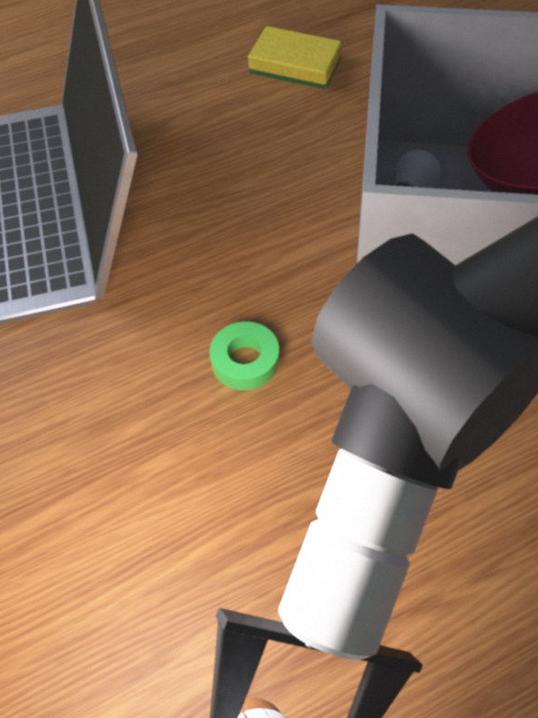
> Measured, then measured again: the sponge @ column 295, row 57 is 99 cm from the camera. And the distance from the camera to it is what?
Relative to the camera, the sponge @ column 295, row 57 sits at a depth of 99 cm.
